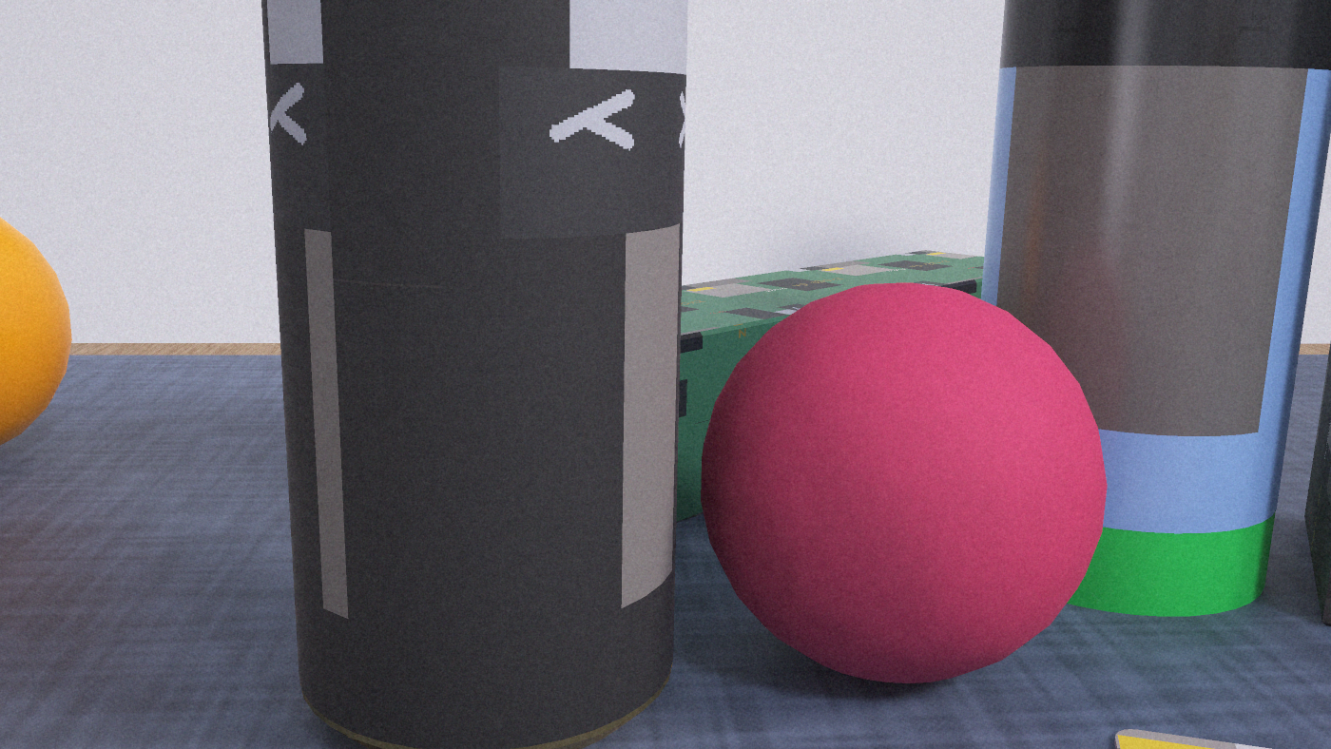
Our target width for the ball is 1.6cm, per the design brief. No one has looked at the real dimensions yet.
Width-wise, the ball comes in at 5.5cm.
